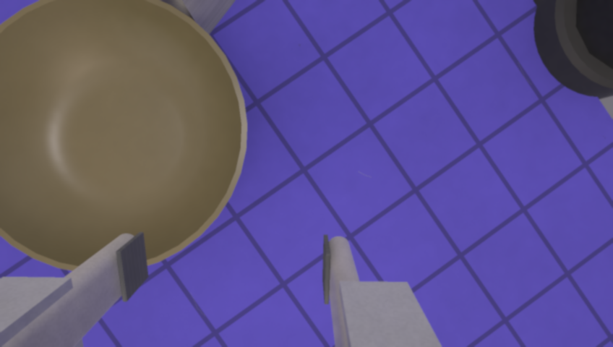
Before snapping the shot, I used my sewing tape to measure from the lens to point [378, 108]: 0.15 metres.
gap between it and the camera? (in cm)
15 centimeters.
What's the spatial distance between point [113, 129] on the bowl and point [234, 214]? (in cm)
6.5 centimeters.
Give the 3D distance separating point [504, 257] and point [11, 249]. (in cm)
22.5 centimeters.
